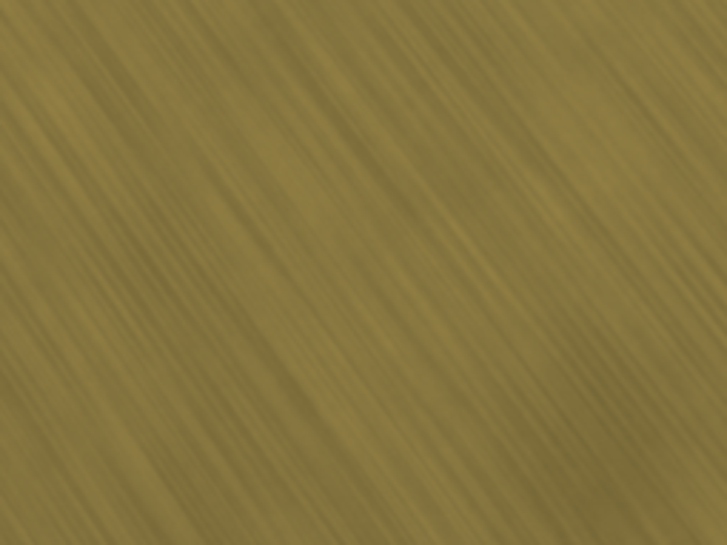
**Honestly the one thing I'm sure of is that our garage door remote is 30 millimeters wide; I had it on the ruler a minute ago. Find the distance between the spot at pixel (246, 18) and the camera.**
I'd say 193 millimeters.

